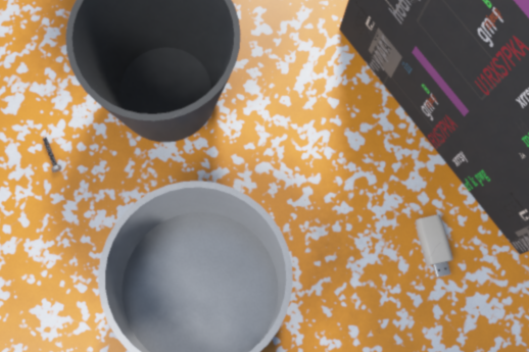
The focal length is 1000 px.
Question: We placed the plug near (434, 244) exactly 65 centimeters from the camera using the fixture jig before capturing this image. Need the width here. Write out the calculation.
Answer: Distance from the camera ≈ 65.0 cm (from the question)
Edges: (422, 250), (448, 242)
Span in pixels = sqrt((448 - 422)^2 + (250 - 242)^2) = 27 px
Real span = distance from the camera * span in pixels / focal length = 65.0 * 27 / 1000 = 1.8 cm
